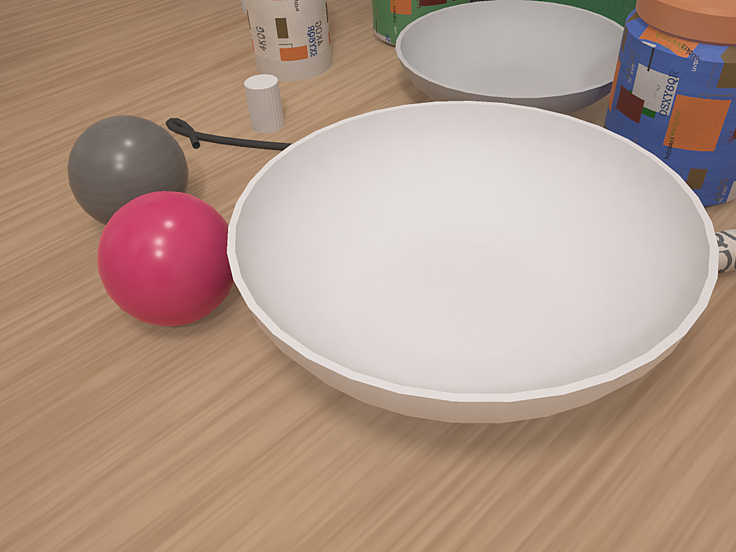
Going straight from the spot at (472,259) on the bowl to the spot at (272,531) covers 15 cm.
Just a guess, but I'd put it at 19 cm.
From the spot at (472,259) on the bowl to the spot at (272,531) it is 15 cm.
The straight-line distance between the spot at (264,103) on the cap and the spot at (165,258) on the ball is 18 cm.
